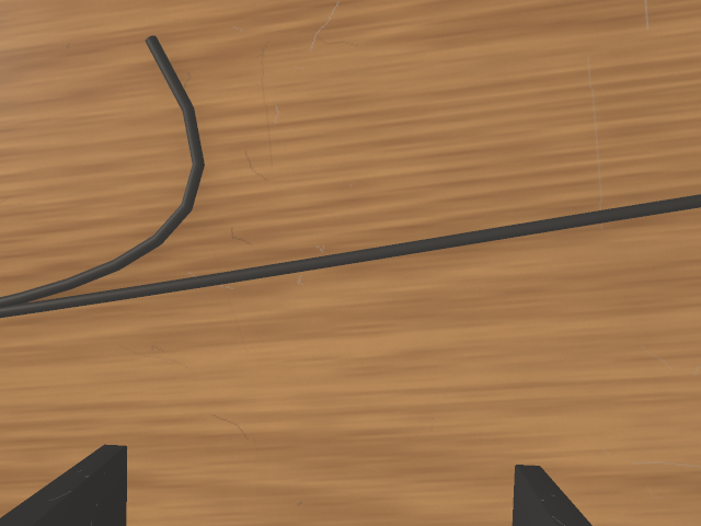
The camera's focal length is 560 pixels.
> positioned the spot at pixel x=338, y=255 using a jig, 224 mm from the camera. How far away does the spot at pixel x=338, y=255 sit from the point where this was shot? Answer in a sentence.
The depth is 224 mm.
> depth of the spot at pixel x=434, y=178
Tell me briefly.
224 mm from the camera.
